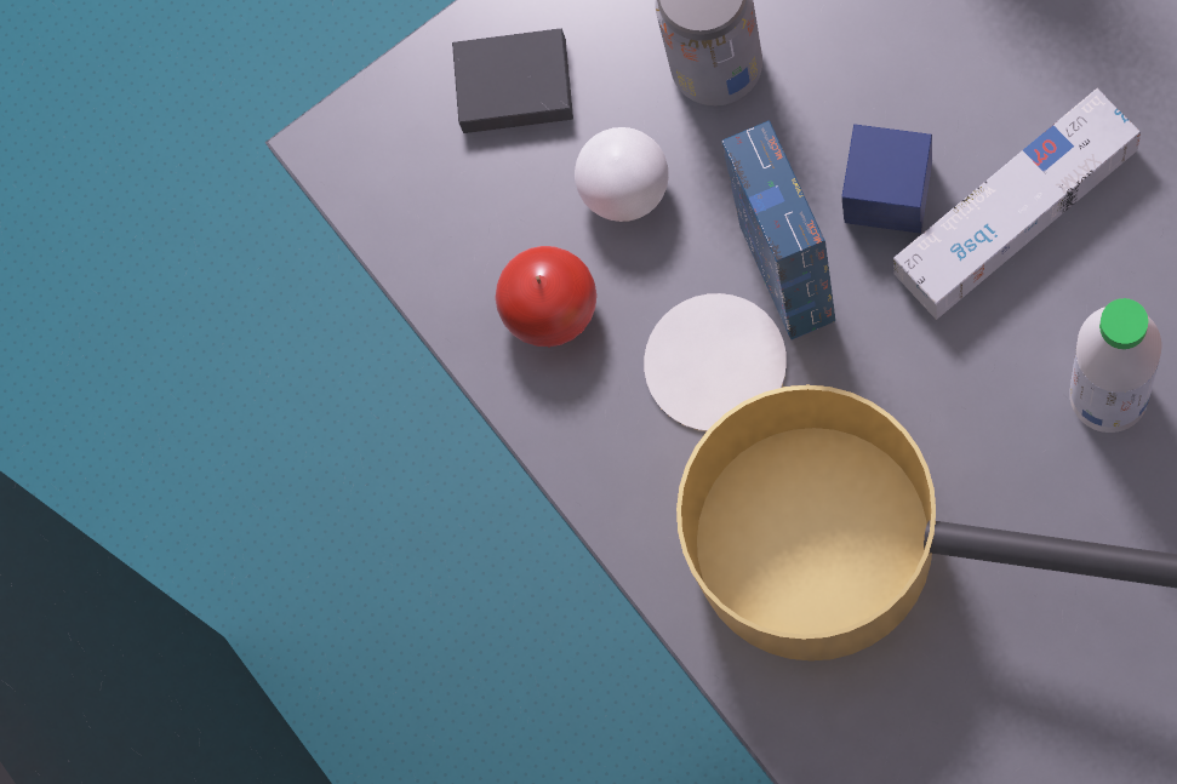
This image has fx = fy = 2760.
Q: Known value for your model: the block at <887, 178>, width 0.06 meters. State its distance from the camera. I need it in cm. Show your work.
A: True size = 6.0 cm (from the question)
Endpoints: (846, 173), (927, 184)
Size in pixels = sqrt((927 - 846)^2 + (184 - 173)^2) = 82 px
Distance from the camera = focal length * true size / size in pixels = 2760 * 6.0 / 82 = 202.0 cm
